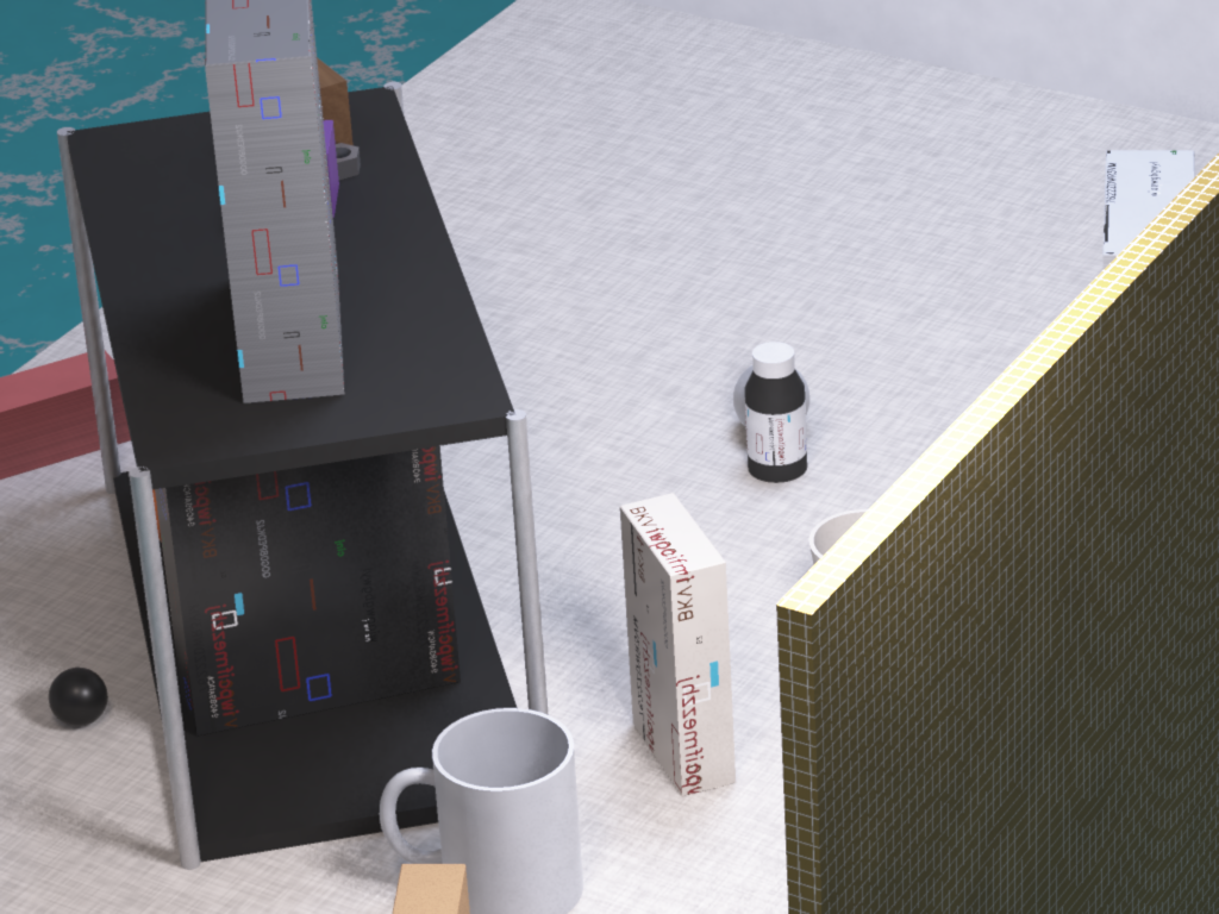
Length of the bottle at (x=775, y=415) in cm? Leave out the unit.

10

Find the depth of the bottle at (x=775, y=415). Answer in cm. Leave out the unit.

300

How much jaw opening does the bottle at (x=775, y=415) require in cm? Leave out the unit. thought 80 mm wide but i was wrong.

4

